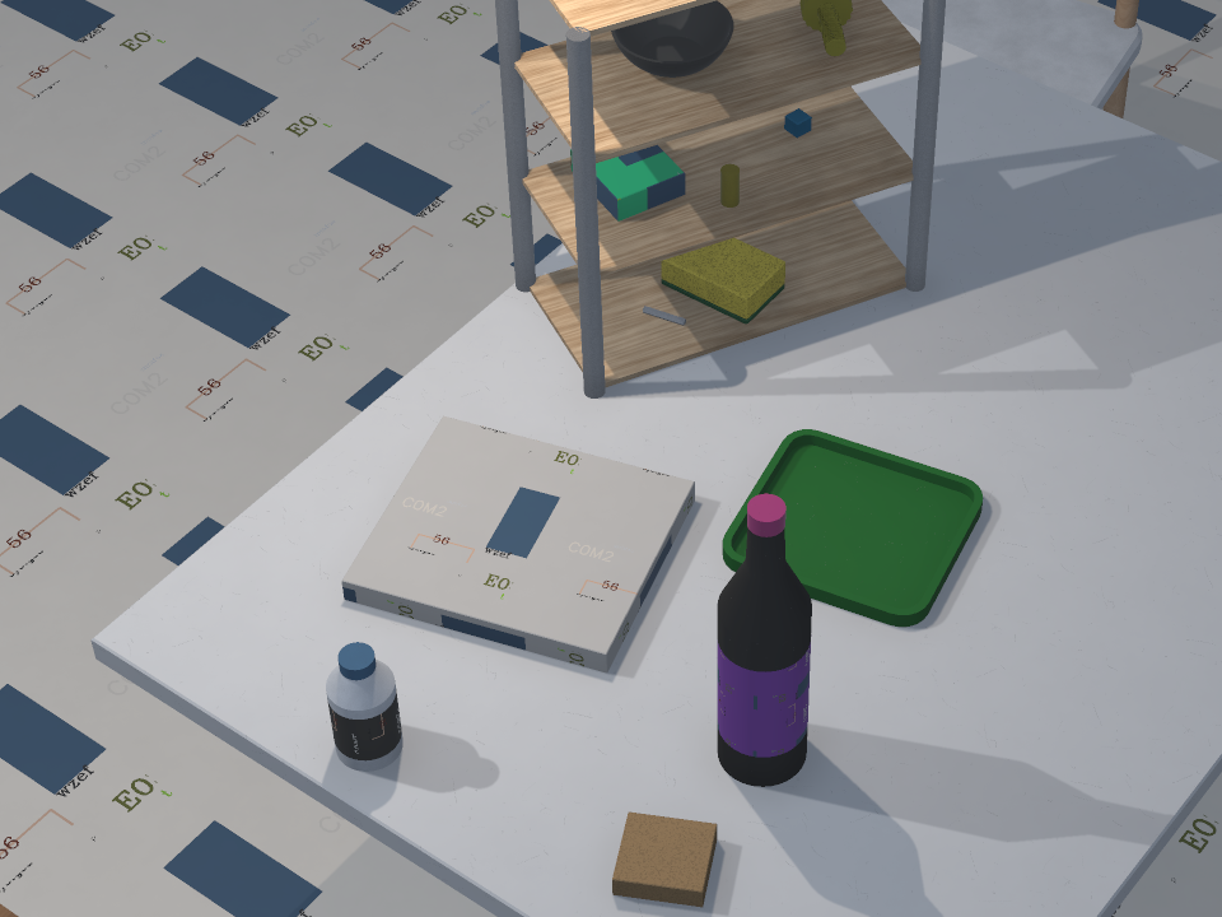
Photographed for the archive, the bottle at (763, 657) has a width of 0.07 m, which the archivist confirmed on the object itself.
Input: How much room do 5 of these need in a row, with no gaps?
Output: 0.35 m
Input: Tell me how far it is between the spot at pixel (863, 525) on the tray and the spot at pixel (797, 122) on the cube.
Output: Approximately 0.4 m
